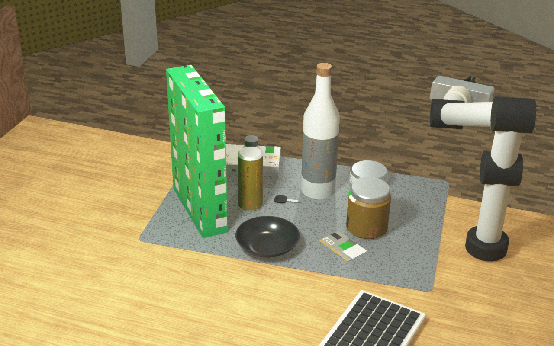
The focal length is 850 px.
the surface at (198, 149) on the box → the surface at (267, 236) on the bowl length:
0.8 ft.
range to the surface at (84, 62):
14.9 ft.
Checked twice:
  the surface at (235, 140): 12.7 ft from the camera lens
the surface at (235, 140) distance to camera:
12.7 ft.
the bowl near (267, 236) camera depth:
5.6 ft.
